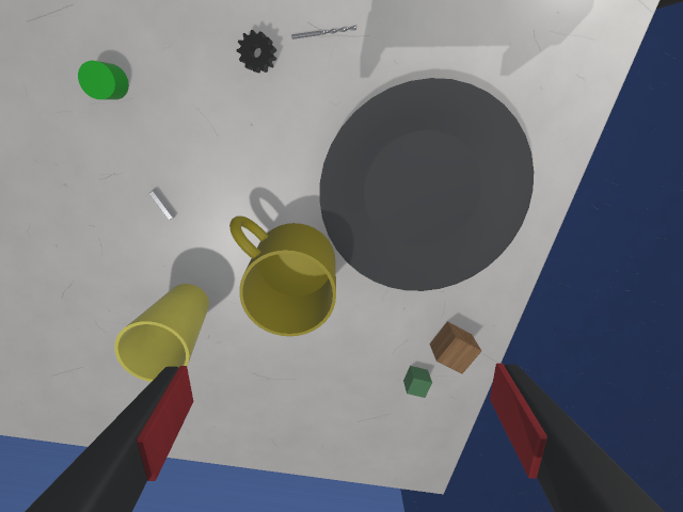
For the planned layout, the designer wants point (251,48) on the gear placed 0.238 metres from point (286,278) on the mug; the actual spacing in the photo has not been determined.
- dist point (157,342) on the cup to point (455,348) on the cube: 0.313 metres
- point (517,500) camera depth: 1.583 metres
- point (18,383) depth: 0.474 metres
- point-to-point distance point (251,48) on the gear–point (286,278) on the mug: 0.223 metres
